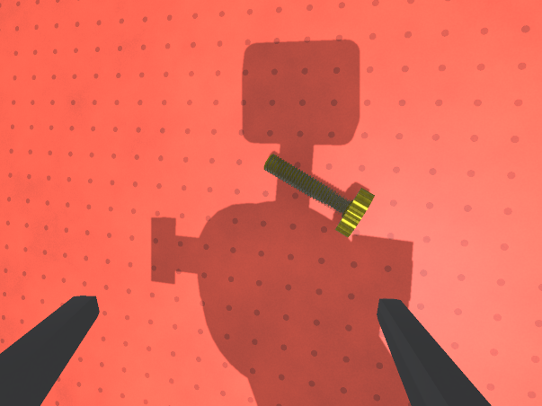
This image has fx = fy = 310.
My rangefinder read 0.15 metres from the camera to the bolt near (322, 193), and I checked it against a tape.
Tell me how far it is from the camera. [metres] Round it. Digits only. 0.15
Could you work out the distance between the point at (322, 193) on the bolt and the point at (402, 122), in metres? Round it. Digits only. 0.05
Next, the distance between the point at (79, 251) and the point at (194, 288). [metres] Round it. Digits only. 0.08
